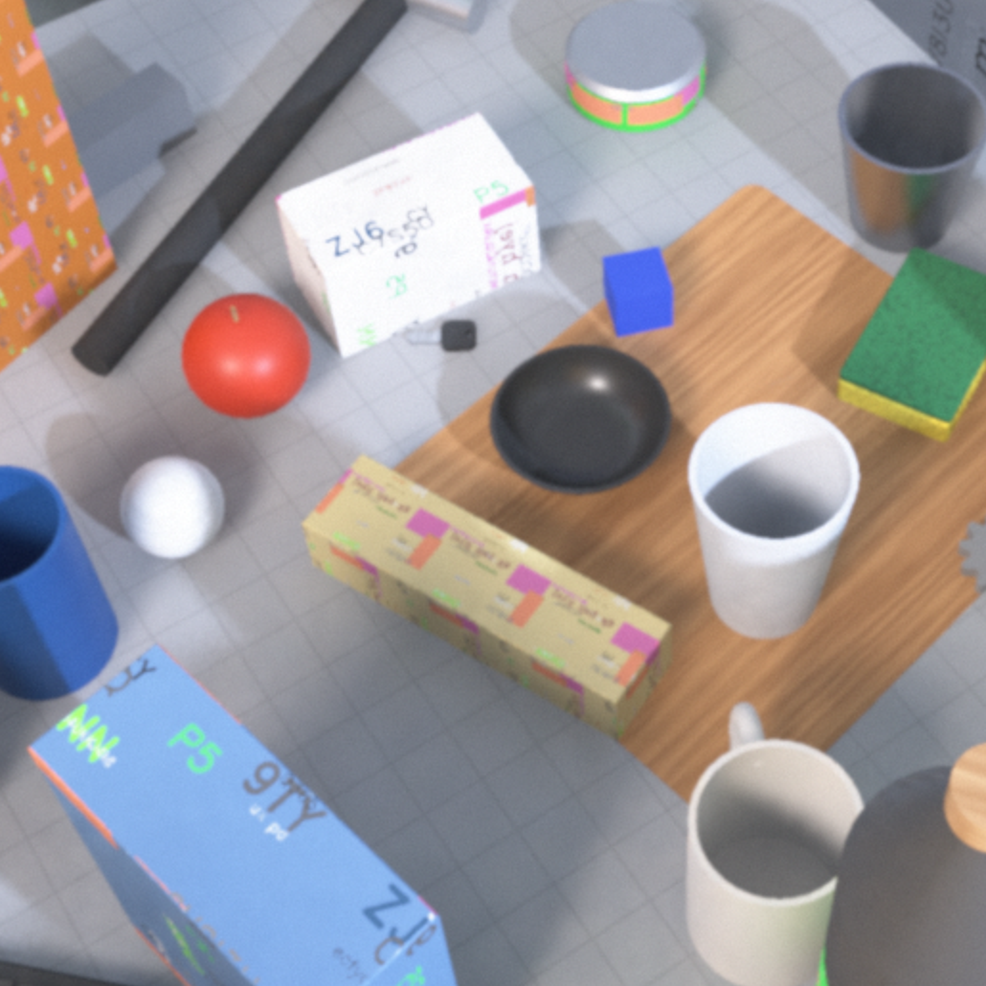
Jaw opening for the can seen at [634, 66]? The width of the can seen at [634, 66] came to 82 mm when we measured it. 82 mm
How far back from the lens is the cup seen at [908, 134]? 1146 mm
